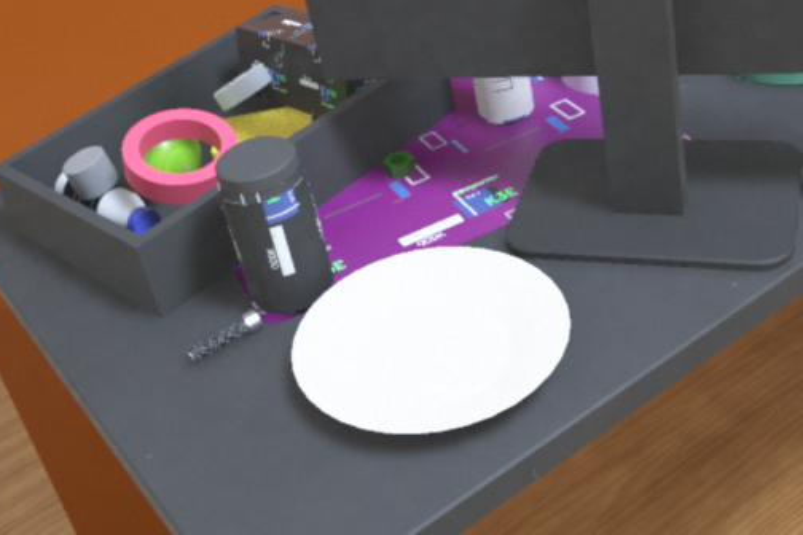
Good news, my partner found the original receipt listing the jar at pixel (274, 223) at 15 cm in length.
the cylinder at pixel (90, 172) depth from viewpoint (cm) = 110.6
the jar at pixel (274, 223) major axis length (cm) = 15
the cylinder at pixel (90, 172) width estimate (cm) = 4.3
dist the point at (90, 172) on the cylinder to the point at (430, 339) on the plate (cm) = 38.8
